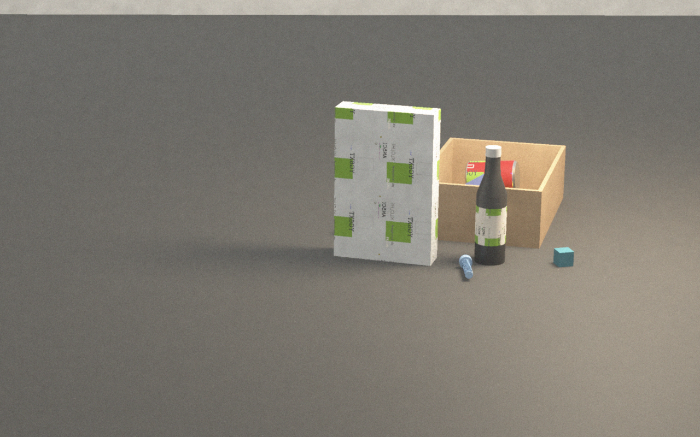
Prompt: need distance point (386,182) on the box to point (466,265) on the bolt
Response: Around 0.22m.

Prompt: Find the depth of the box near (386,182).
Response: Around 3.11m.

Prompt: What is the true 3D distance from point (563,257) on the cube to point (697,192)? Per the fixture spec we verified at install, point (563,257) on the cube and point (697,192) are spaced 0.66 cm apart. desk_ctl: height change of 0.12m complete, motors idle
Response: I think there's been a mix-up: it looks like 0.66m, not 0.66 cm.

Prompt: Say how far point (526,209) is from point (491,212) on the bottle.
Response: Around 0.15m.

